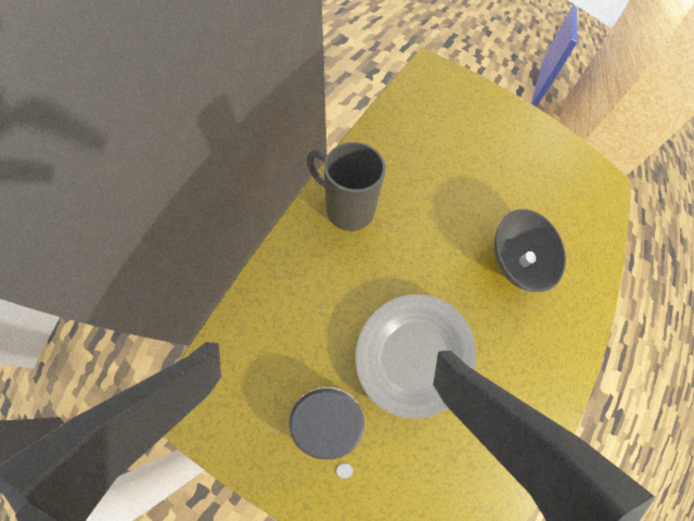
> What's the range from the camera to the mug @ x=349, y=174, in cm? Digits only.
41.8
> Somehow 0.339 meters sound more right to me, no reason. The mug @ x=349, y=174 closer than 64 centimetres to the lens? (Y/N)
Y.
